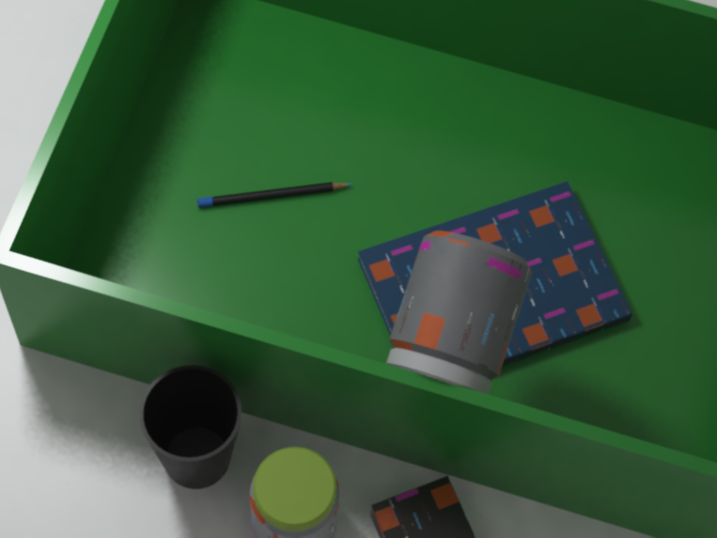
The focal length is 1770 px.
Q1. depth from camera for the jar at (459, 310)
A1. Roughly 1.3 m.

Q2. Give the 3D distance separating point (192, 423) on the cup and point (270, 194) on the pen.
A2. Roughly 0.2 m.

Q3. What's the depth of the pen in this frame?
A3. Roughly 1.6 m.

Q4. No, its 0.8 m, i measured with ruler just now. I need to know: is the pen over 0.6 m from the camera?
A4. Yes.

